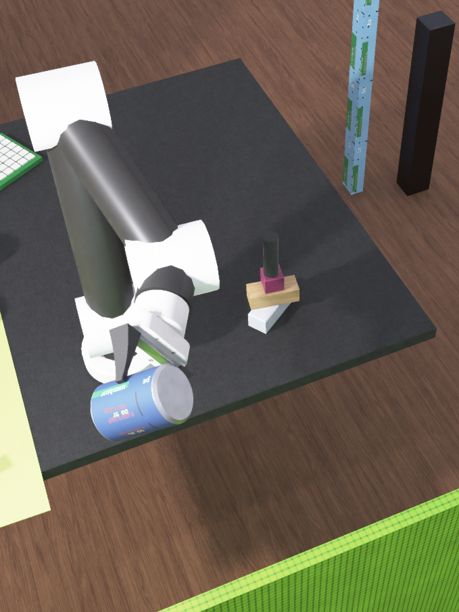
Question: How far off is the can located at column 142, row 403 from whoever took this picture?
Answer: 104.7 cm.

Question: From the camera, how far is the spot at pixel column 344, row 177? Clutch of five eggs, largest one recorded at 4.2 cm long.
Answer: 298.4 cm.

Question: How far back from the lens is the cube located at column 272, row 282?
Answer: 147.5 cm.

